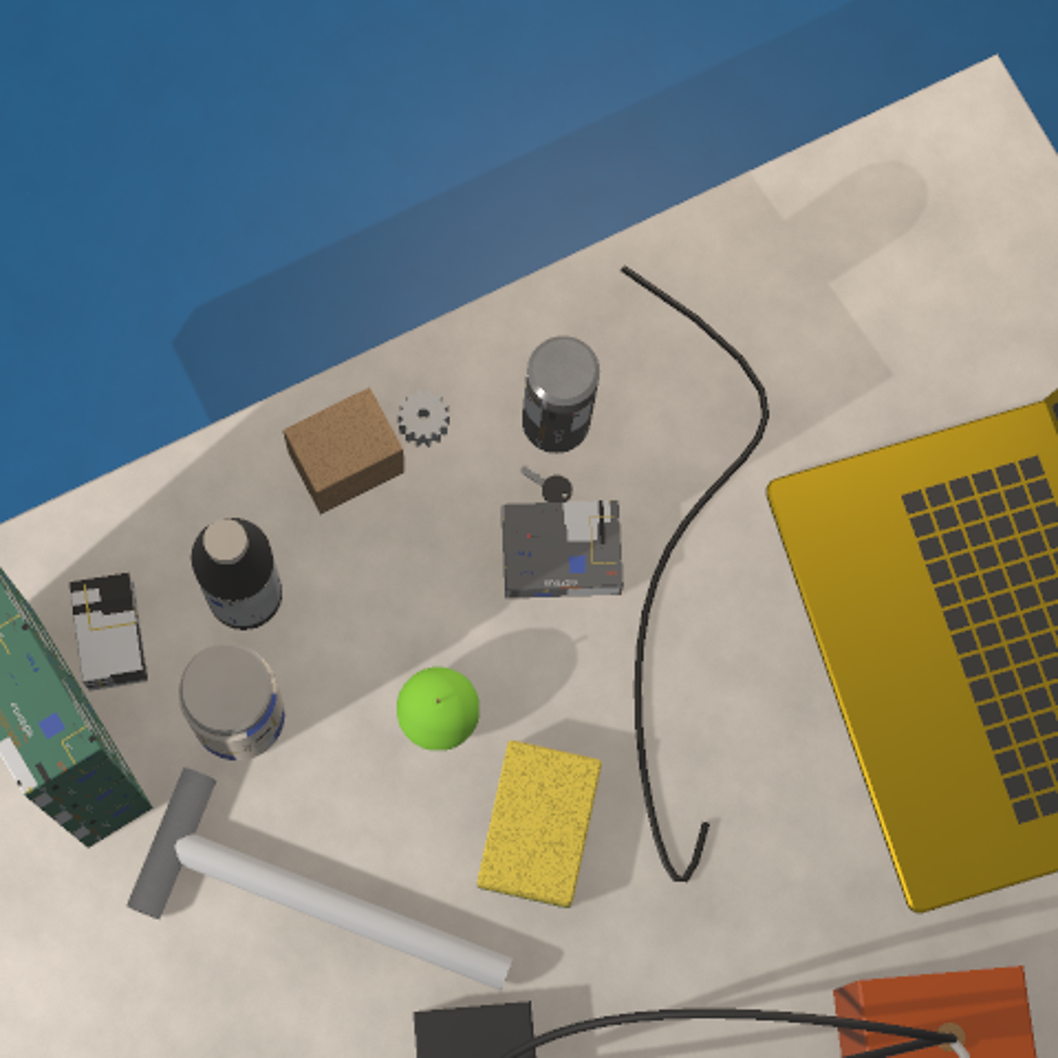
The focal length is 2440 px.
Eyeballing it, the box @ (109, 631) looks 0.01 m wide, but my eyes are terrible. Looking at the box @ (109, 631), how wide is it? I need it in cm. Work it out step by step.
Distance from the camera ≈ 182.1 cm
Endpoints: (78, 636), (139, 627)
Apparent span = sqrt((139 - 78)^2 + (636 - 627)^2) = 62 px
Real span = distance from the camera * apparent span / focal length = 182.1 * 62 / 2440 = 4.6 cm
